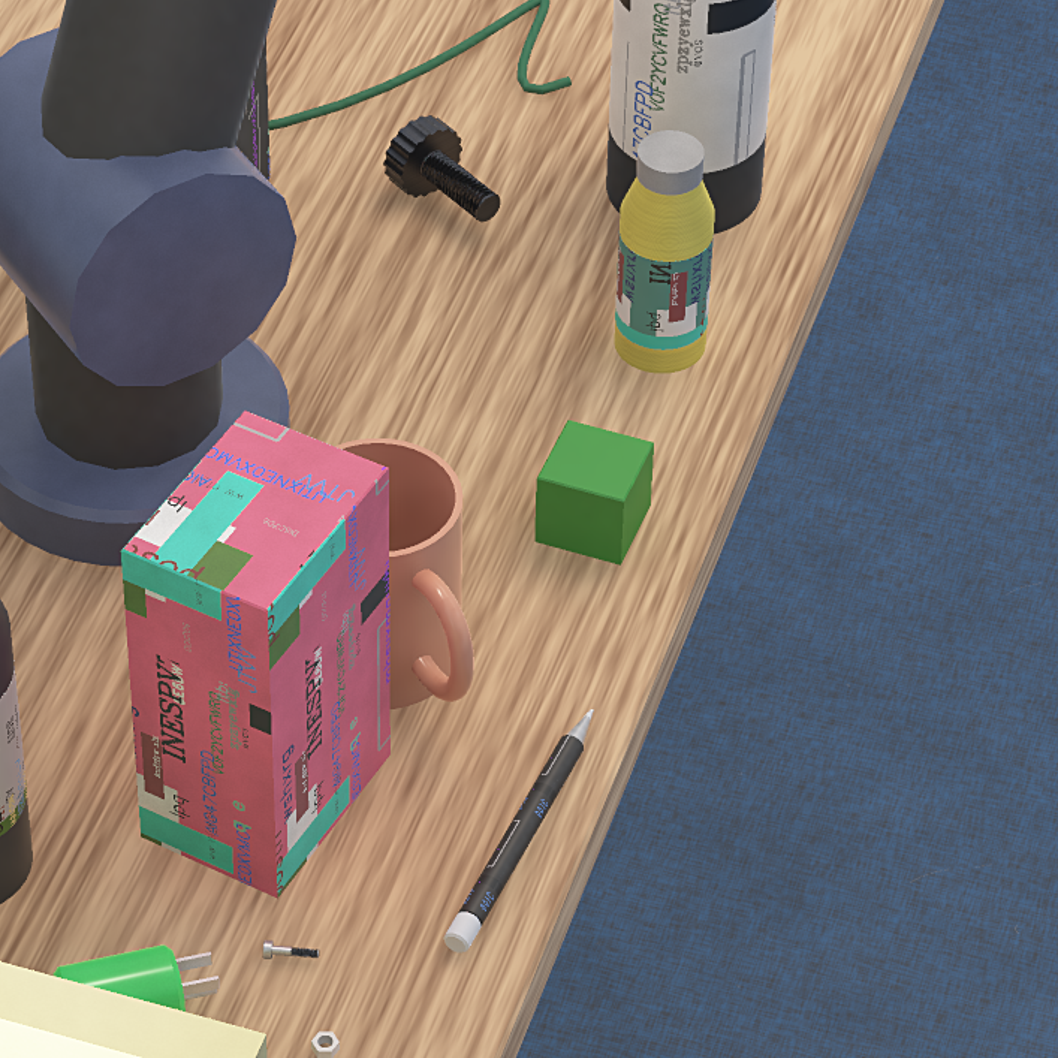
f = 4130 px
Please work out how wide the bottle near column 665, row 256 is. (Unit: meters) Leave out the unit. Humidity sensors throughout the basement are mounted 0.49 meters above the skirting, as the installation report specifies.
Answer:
0.04
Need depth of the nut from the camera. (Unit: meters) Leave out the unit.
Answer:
1.64
